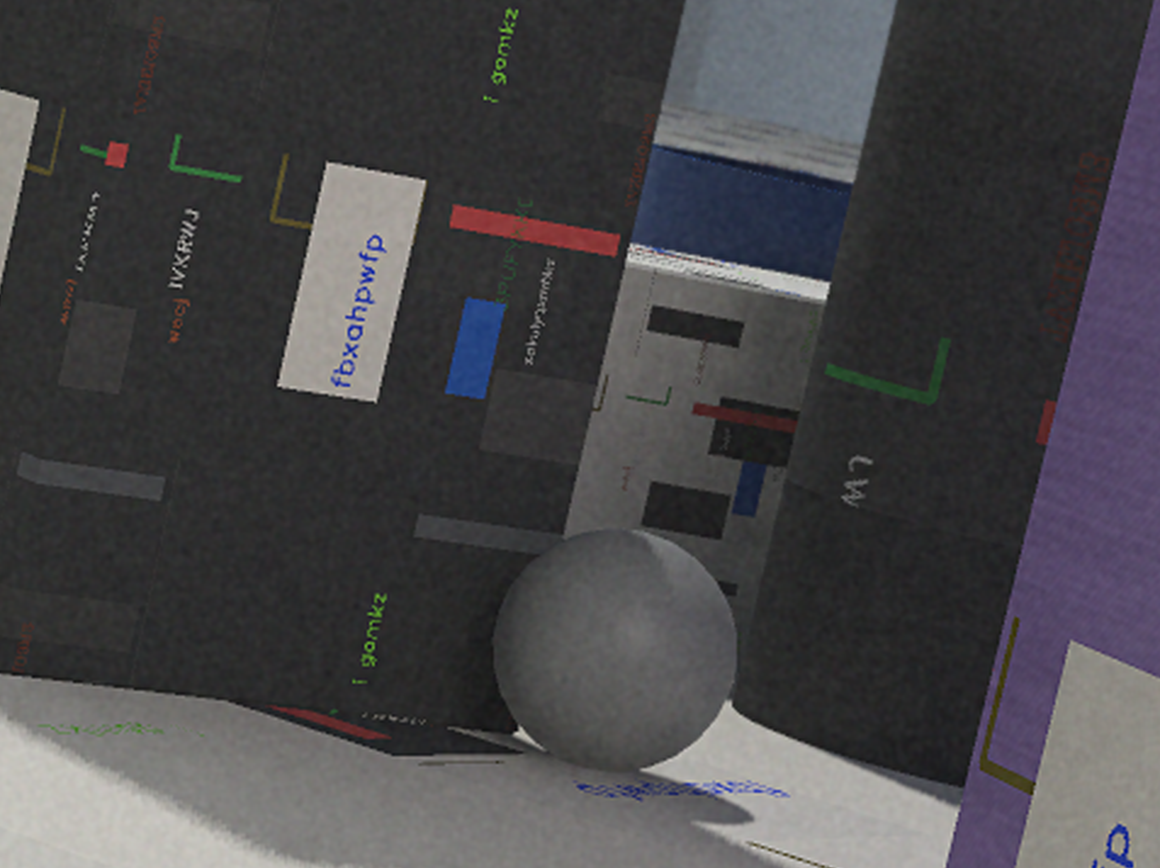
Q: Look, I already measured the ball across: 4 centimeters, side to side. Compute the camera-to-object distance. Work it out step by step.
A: Actual size ~ 4.0 cm (as stated)
Edge pixels: (494, 650), (735, 650)
Apparent size = 735 - 494 = 241 px
Focal length ~ 5230 px
Depth = focal length * actual size / apparent size = 5230 * 4.0 / 241 = 86.8 cm
